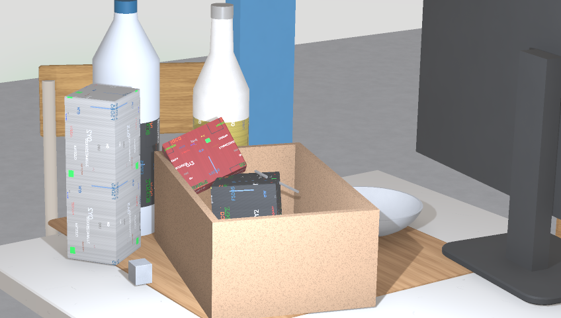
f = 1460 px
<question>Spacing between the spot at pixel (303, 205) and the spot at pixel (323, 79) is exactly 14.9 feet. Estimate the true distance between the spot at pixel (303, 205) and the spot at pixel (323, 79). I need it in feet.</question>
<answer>14.9</answer>
